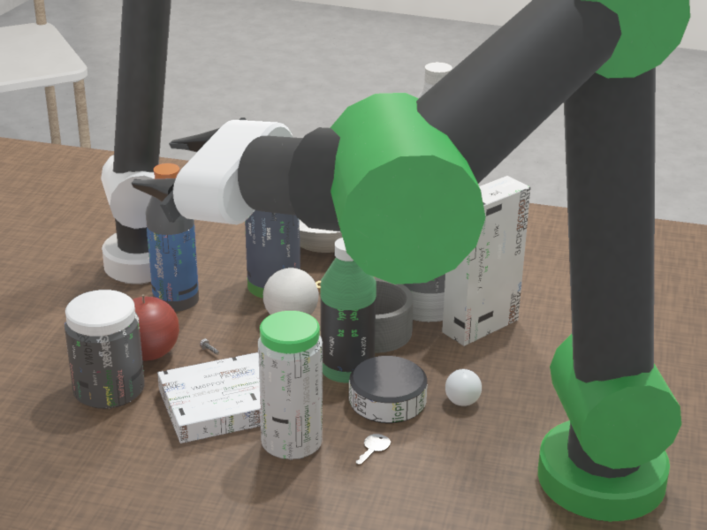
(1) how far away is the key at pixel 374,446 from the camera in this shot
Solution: Relative to the camera, the key at pixel 374,446 sits at a depth of 1273 mm.
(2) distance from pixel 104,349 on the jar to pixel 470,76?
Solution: Between pixel 104,349 on the jar and pixel 470,76, the distance is 586 mm.
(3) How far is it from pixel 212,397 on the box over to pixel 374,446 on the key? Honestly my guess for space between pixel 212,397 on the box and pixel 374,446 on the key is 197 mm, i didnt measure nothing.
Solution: The Euclidean distance from pixel 212,397 on the box to pixel 374,446 on the key measures 183 mm.
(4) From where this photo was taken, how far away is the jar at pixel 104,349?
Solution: The z-distance from the camera to the jar at pixel 104,349 is 1284 mm.
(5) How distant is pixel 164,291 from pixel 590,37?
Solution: Going straight from pixel 590,37 to pixel 164,291 covers 734 mm.
